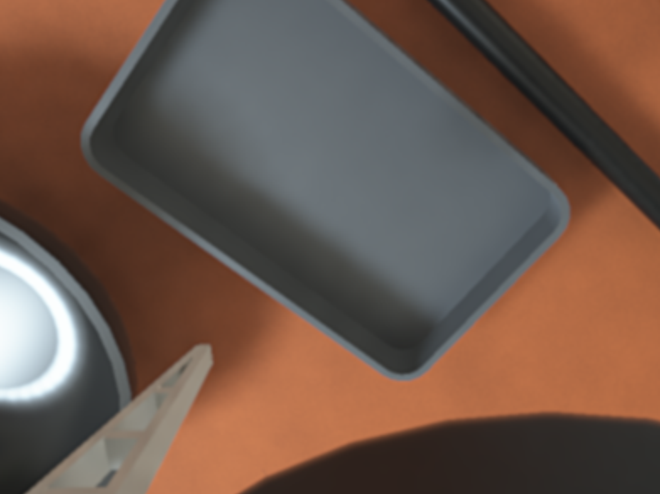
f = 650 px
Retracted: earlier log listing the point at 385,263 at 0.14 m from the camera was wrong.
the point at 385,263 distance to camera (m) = 0.19
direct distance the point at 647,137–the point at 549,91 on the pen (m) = 0.03
